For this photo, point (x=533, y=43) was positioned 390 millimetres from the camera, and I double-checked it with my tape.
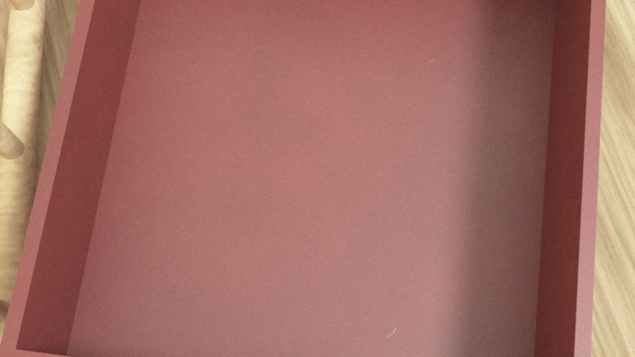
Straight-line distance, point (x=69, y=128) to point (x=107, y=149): 52 millimetres.
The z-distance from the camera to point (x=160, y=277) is 361 millimetres.
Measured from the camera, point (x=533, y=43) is 390 millimetres away.
